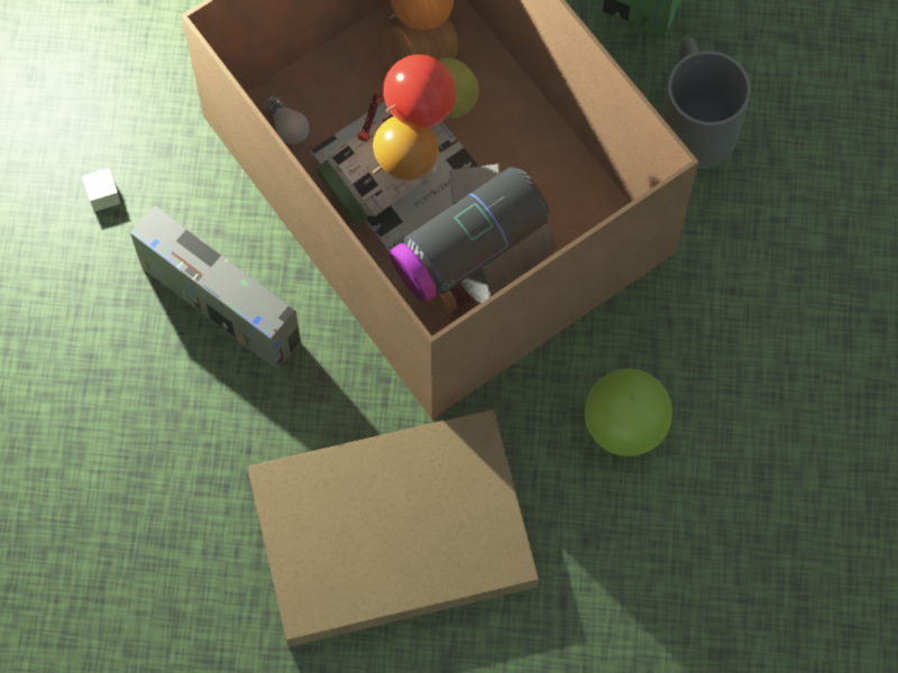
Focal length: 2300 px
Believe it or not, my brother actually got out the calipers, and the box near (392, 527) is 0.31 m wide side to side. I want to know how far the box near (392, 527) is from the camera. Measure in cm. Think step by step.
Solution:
Actual span = 31.0 cm (given)
Edges: (267, 556), (517, 498)
Apparent span = √((517 − 267)² + (556 − 498)²) = 257 px
Depth = focal length × actual span / apparent span = 2300 × 31.0 / 257 = 277.4 cm
